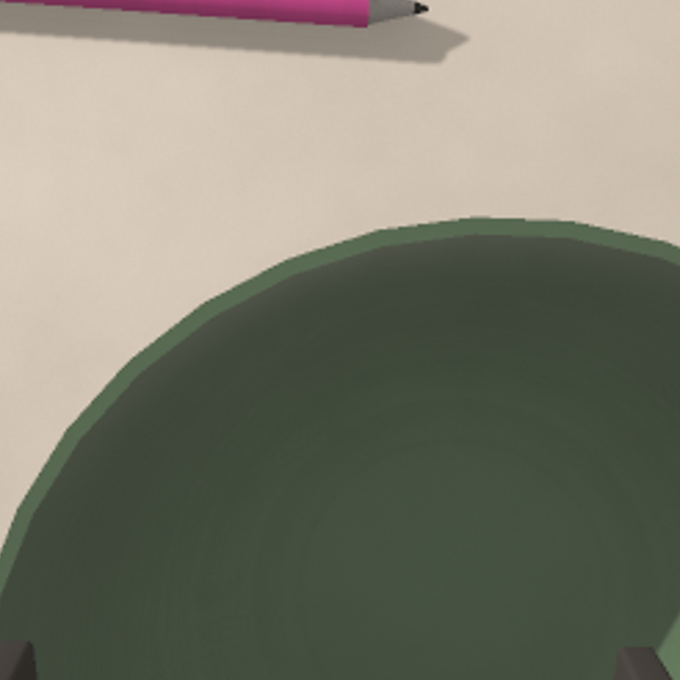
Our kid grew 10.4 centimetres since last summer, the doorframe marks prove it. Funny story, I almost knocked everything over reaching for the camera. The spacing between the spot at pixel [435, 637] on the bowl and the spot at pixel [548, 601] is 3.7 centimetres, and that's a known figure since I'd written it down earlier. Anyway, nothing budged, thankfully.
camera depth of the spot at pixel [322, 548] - 26.1 centimetres
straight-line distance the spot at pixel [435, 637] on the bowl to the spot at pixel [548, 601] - 3.7 centimetres
